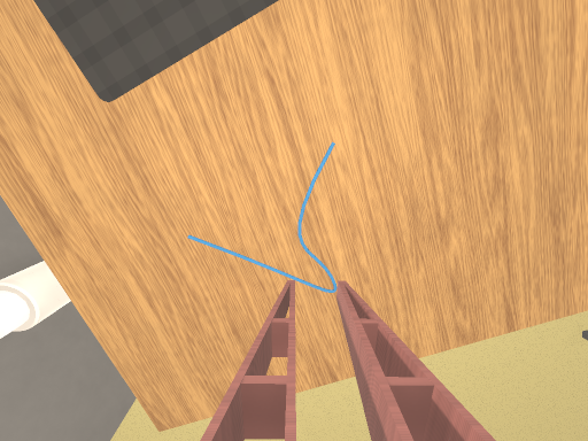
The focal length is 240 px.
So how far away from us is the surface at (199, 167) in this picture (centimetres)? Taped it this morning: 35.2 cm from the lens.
35.2cm.

